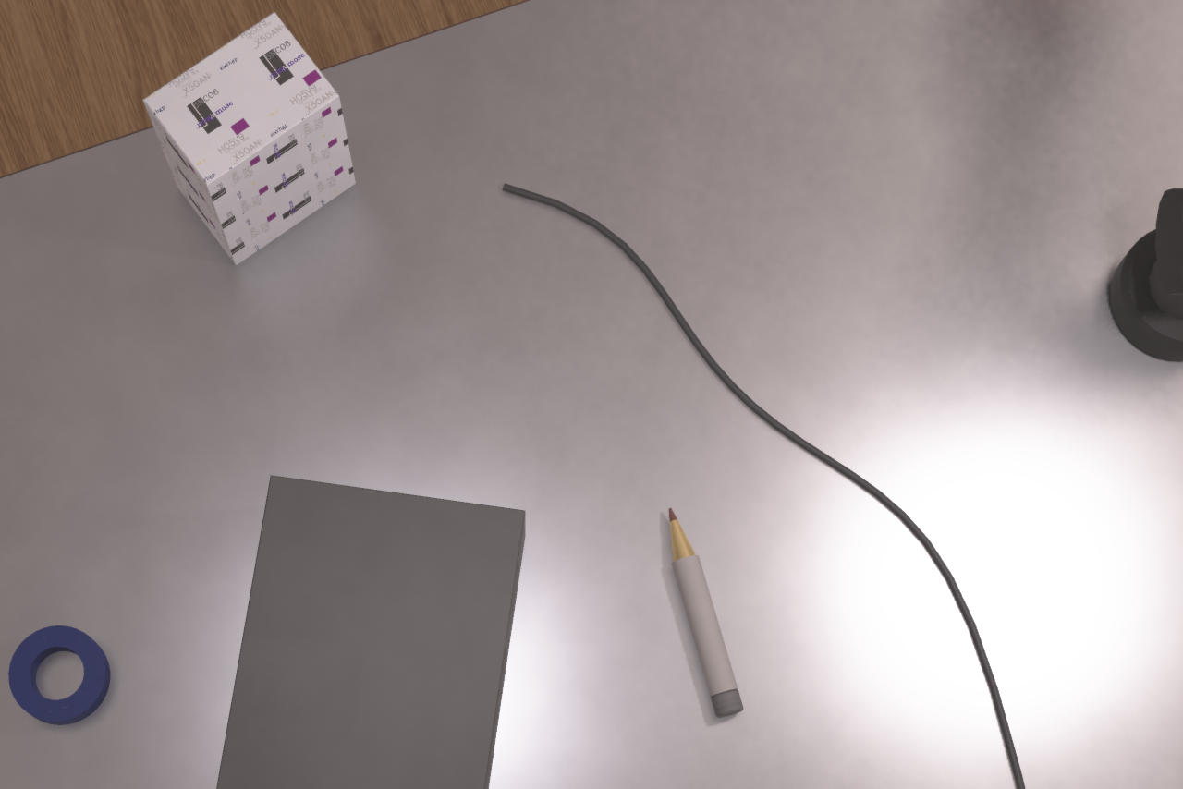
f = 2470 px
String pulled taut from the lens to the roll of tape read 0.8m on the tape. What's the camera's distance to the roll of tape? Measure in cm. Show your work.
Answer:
Distance = 80.0 cm (your figure)
So the depth is 80.0 cm.
